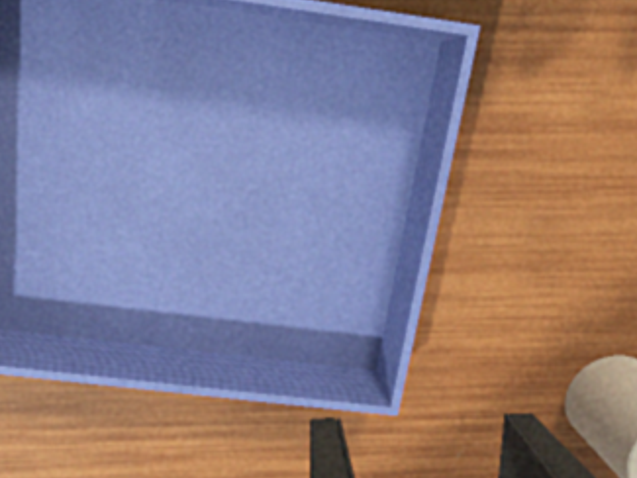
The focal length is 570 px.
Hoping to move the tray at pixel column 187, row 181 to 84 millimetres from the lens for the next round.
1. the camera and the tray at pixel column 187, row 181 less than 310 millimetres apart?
yes
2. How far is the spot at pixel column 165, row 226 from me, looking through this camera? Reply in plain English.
It's roughly 208 millimetres from the lens.
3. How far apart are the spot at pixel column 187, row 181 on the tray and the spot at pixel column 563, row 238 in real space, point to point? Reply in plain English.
I get 145 millimetres.
